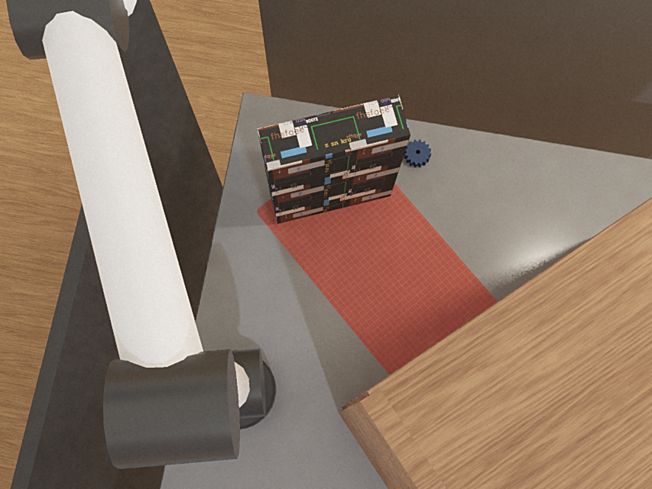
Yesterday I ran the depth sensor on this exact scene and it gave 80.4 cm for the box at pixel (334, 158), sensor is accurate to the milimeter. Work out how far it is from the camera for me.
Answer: 80.4 cm
